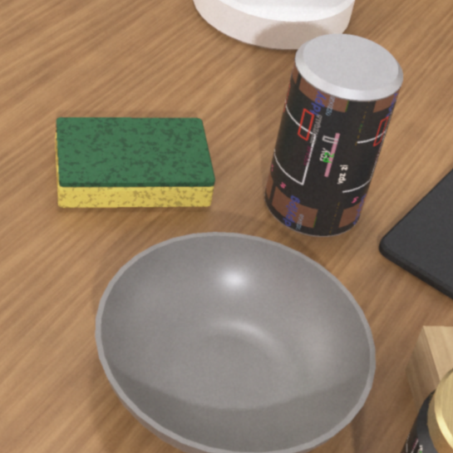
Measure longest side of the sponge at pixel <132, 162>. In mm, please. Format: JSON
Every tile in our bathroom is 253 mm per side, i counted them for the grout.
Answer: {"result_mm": 103}
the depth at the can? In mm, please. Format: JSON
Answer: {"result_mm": 604}
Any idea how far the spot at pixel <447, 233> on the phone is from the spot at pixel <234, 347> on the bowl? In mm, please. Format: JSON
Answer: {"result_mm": 180}
